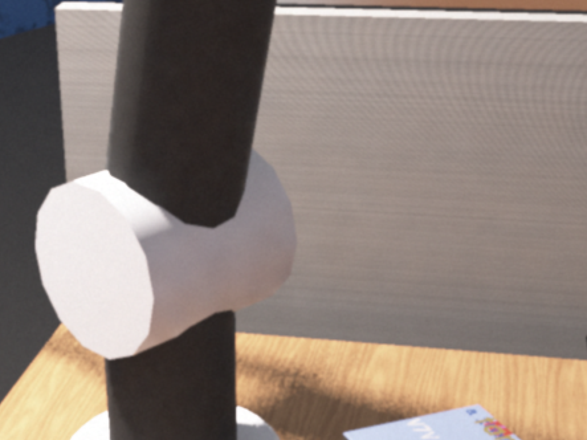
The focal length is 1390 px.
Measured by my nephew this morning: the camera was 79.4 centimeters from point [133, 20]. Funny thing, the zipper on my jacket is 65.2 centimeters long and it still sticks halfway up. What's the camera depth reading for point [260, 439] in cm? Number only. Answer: 95.9
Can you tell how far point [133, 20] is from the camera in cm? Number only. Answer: 79.4
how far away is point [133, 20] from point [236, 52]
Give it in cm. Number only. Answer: 6.2
